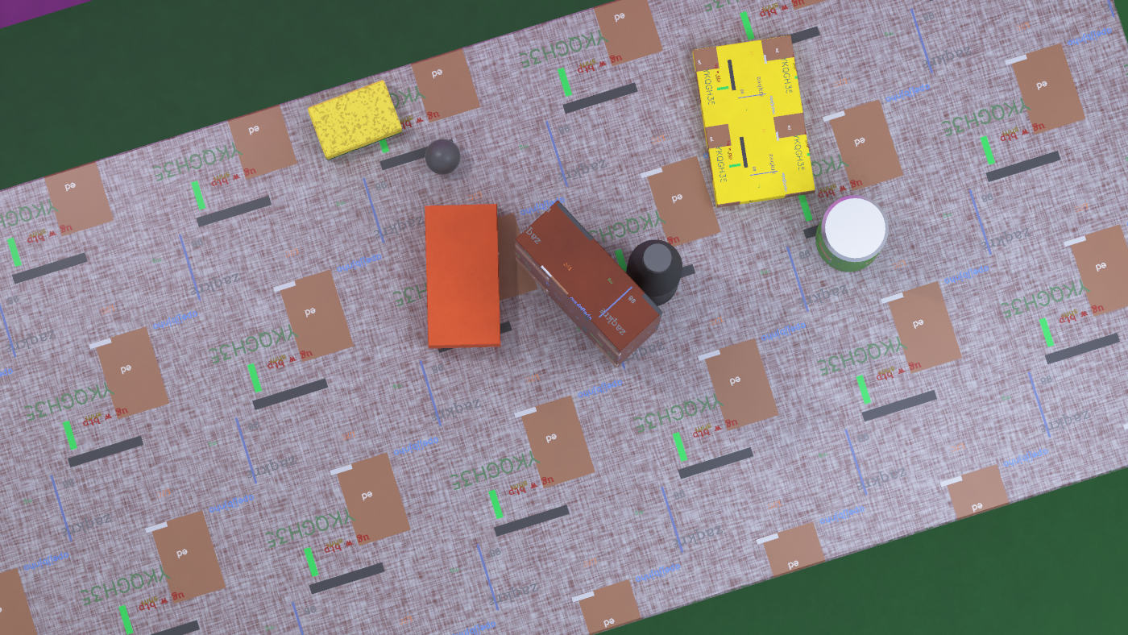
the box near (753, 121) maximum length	0.18 metres
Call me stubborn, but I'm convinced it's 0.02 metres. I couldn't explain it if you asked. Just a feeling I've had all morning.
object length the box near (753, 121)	0.18 metres
